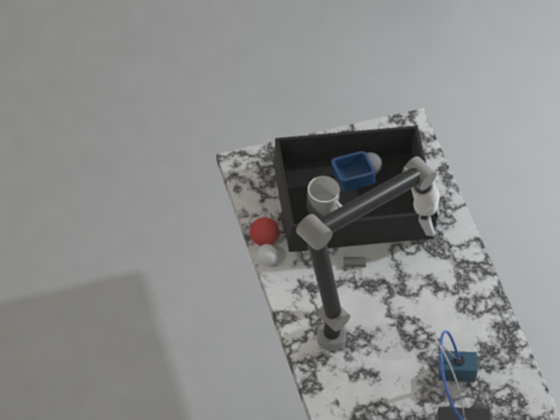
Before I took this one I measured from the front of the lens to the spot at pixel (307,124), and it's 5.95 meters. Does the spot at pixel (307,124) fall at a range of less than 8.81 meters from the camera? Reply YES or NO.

YES.

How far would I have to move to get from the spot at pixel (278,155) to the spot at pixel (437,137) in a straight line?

Straight line: 1.23 meters.

